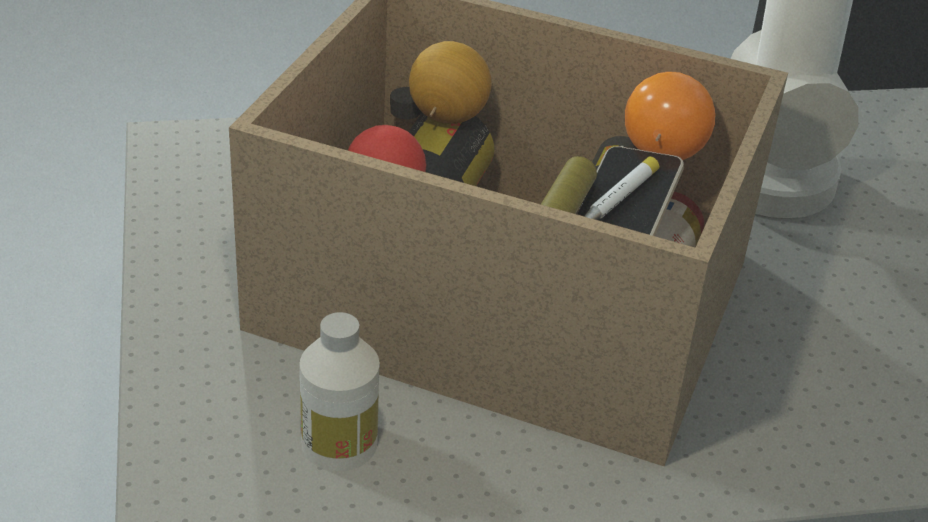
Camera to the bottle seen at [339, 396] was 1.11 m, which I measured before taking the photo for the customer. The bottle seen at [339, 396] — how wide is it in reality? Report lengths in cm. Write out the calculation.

Distance from the camera ~ 111.0 cm (from the question)
Opposite edges: (300, 391), (378, 391)
Span in the image = 378 - 300 = 78 px
Focal length ~ 1400 px
Real span = distance from the camera * span in the image / focal length = 111.0 * 78 / 1400 = 6.2 cm
